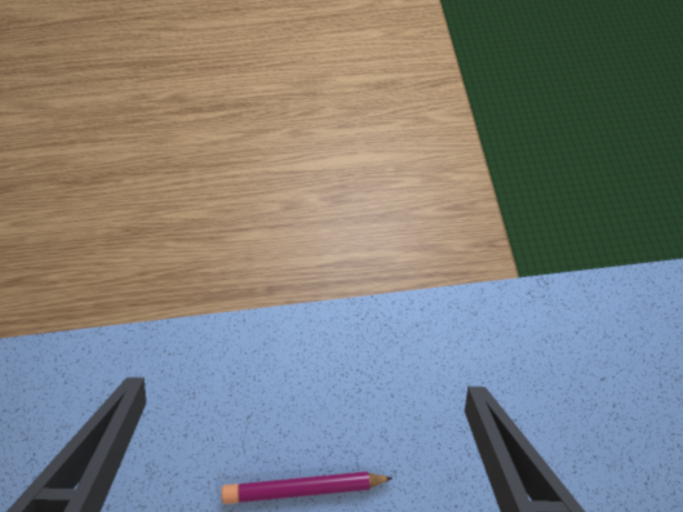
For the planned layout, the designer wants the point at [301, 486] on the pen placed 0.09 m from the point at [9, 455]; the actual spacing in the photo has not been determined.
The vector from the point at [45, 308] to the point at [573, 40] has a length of 1.517 m.
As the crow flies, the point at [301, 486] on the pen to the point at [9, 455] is 0.177 m.
